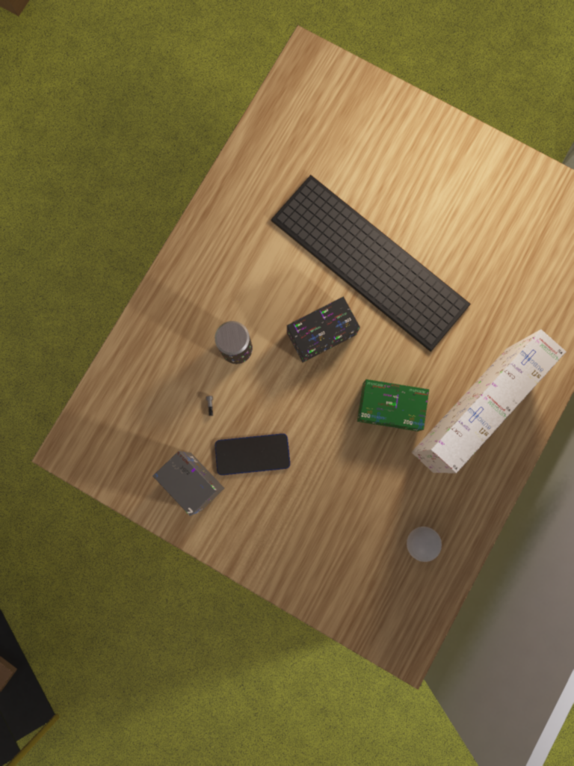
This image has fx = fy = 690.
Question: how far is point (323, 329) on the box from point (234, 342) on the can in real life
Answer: approximately 0.18 meters

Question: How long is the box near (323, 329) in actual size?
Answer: approximately 0.13 meters

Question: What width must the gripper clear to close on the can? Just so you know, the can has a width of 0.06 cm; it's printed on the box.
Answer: Roughly 0.06 meters. The 0.06 cm figure must have the wrong number or unit.

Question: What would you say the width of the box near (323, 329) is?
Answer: approximately 0.08 meters

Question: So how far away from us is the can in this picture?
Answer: approximately 1.3 meters

